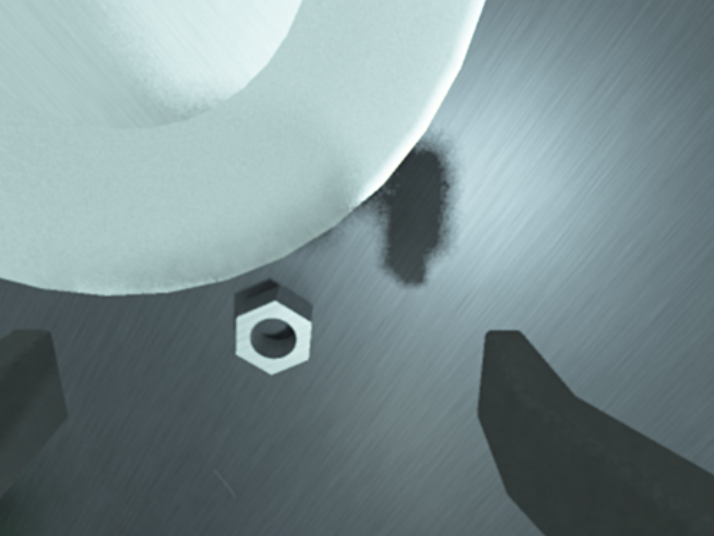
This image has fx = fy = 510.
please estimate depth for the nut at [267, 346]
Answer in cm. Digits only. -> 14.4
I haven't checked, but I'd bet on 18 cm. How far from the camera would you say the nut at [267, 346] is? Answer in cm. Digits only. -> 14.4
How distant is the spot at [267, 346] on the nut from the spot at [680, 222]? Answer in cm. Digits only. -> 11.8
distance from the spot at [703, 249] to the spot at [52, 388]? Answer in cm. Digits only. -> 16.2
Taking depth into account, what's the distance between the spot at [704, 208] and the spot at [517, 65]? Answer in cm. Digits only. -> 6.6
